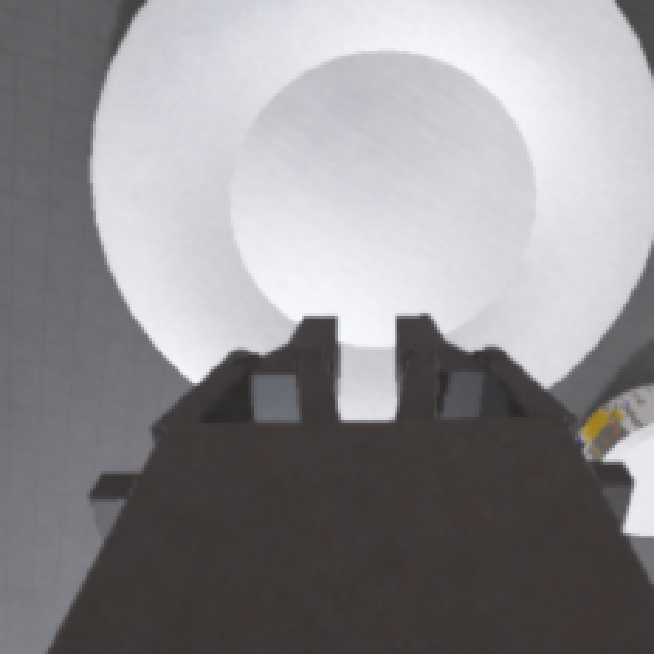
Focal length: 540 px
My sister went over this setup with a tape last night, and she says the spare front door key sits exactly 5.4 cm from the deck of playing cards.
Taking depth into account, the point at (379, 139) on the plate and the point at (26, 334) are 19.2 cm apart.
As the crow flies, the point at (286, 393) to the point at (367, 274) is 14.2 cm.
